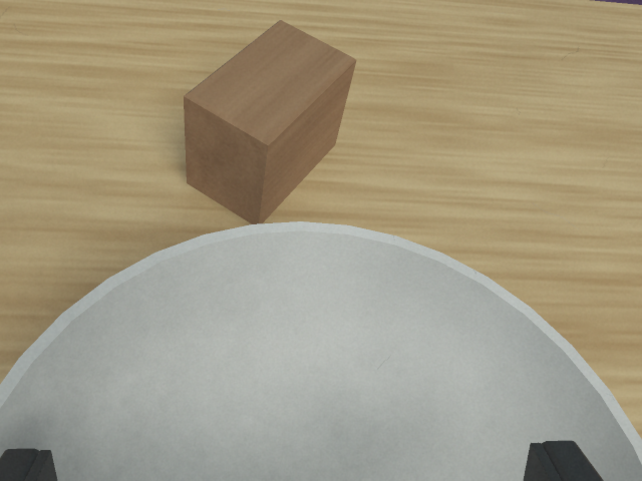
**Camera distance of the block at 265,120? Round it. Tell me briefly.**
Roughly 0.19 m.

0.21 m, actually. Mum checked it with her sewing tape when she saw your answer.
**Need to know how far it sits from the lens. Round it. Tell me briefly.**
0.21 m, going by the figure you gave.

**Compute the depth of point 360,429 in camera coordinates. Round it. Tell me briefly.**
0.2 m from the camera.

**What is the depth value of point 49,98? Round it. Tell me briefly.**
Depth: 0.27 m.

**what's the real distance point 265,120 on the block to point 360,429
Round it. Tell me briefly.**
Straight line: 0.11 m.

